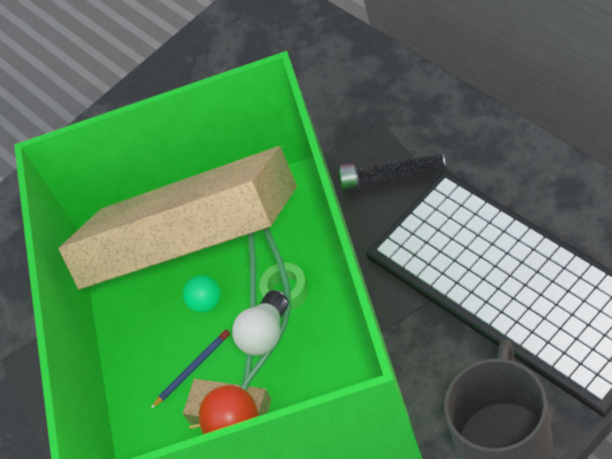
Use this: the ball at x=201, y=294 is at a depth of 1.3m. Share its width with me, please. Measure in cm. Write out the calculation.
Distance from the camera = 130.0 cm (as stated)
Edges: (183, 294), (219, 294)
Apparent span = 219 - 183 = 36 px
Focal length: about 1190 px
Actual span = distance from the camera * apparent span / focal length = 130.0 * 36 / 1190 = 3.9 cm
